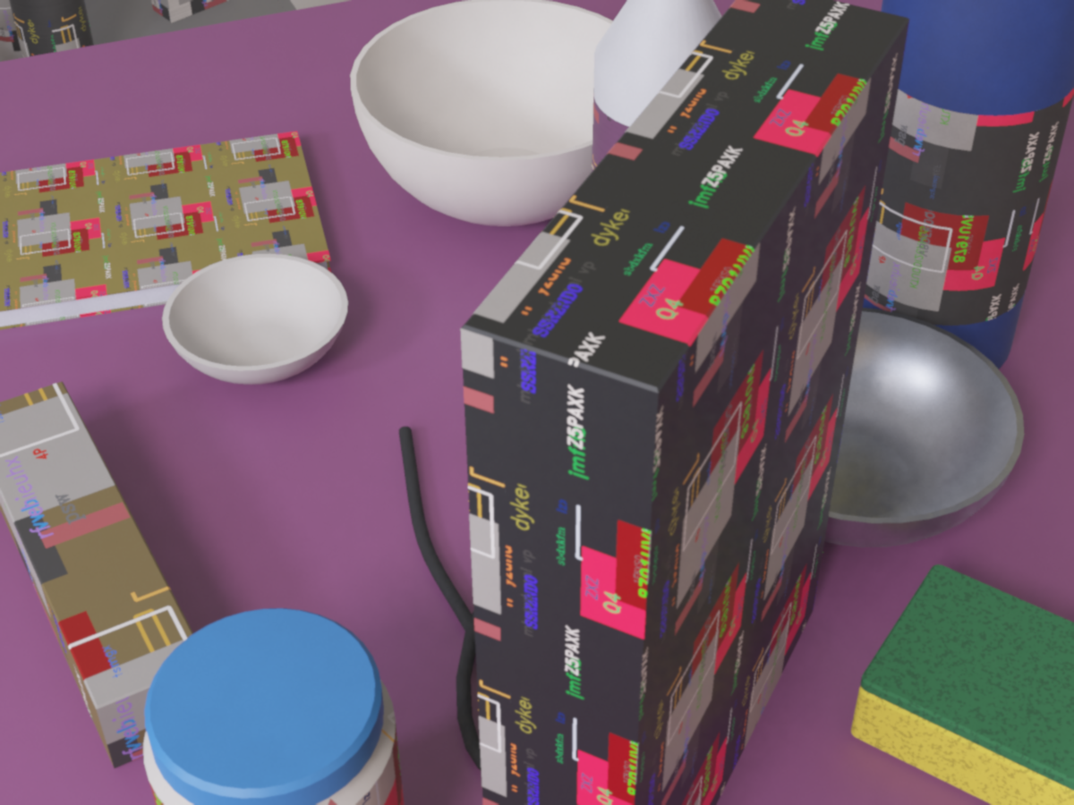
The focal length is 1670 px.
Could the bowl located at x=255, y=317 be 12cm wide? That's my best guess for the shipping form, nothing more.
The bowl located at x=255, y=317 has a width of 9cm.
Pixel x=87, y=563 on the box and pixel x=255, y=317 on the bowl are 20cm apart.
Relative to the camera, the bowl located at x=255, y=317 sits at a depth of 84cm.
